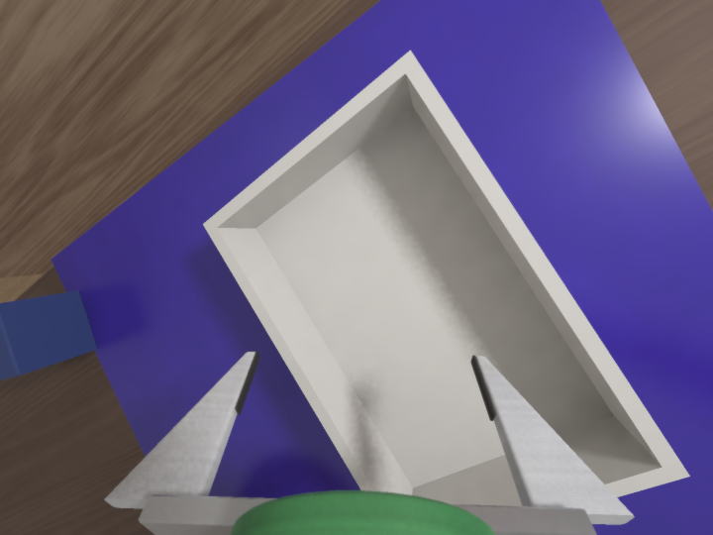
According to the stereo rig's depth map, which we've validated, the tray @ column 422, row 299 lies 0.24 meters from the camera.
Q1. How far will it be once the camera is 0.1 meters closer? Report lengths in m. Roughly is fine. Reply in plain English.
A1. It works out to 0.14 meters.

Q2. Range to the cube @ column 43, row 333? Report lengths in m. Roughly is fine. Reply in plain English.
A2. Measured from the camera, the cube @ column 43, row 333 is 0.31 meters away.

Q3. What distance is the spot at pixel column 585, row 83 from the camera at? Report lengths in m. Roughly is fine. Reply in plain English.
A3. Seen from the camera, the spot at pixel column 585, row 83 lies at a depth of 0.2 meters.

